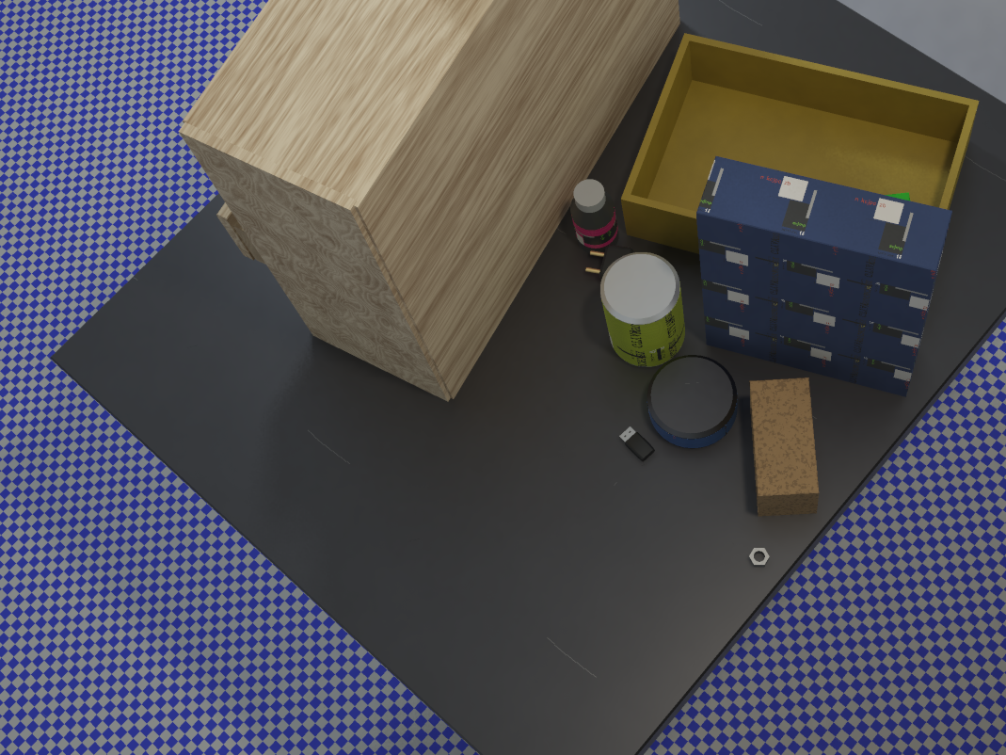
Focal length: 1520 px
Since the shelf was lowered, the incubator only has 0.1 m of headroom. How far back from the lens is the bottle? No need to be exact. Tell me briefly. About 1.5 m from the camera.
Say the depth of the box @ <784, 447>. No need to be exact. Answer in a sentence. That's 1.4 m.
